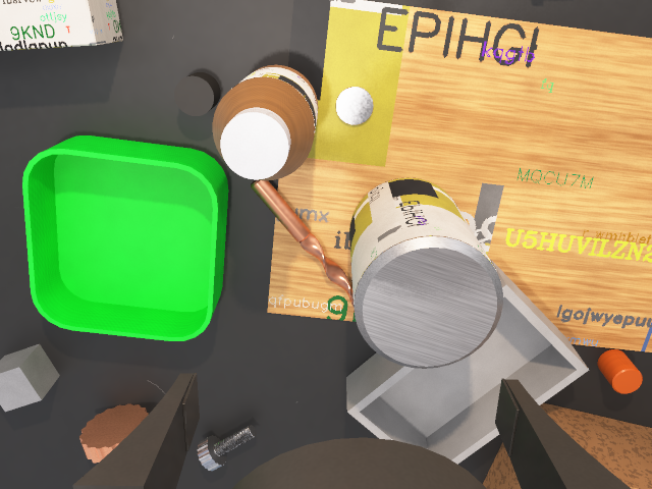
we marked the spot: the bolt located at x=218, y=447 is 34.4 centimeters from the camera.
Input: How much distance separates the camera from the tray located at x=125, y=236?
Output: roughly 30.4 centimeters
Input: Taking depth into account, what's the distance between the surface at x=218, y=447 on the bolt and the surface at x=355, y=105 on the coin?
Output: roughly 21.3 centimeters
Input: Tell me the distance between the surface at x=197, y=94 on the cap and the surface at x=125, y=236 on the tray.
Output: roughly 8.9 centimeters
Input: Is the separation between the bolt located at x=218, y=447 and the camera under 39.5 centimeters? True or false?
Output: true
